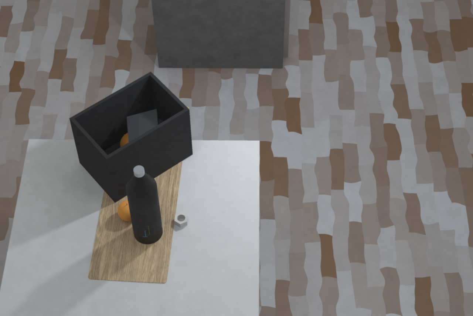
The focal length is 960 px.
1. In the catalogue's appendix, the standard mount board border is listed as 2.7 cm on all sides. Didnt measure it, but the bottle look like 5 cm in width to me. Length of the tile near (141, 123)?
approximately 10 cm
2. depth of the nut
approximately 293 cm
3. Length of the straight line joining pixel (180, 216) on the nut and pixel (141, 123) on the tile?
approximately 32 cm
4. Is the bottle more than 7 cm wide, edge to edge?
yes
